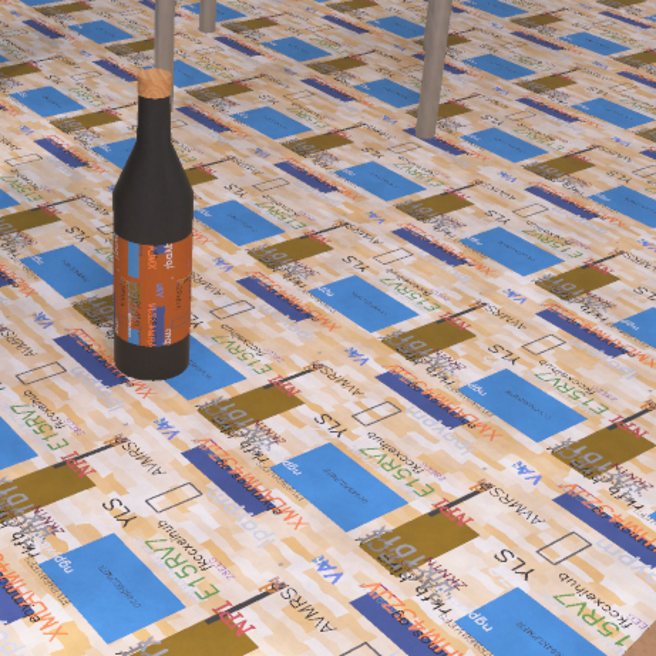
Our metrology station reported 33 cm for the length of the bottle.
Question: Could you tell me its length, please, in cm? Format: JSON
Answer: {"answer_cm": 33}

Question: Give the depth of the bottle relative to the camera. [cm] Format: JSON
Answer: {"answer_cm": 128.8}

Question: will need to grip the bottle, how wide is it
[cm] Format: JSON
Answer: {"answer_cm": 8}

